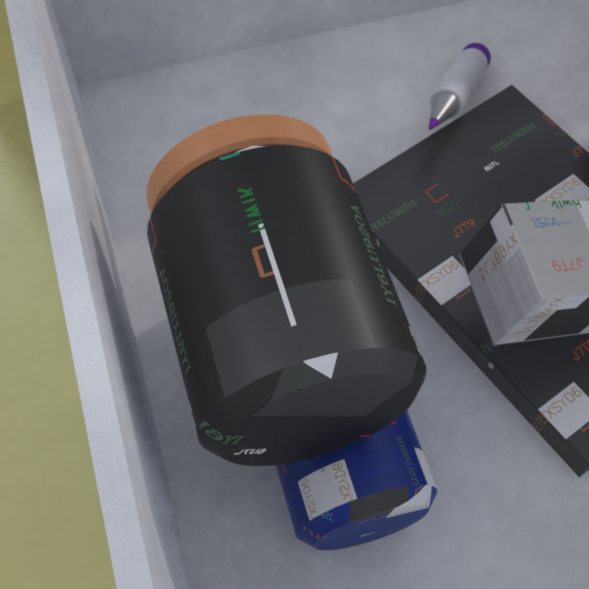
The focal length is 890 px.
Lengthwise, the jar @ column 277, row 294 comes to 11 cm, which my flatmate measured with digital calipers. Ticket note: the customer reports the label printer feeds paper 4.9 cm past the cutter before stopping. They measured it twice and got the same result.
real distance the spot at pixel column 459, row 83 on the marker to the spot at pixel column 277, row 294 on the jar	19.9 cm
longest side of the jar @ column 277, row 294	11 cm
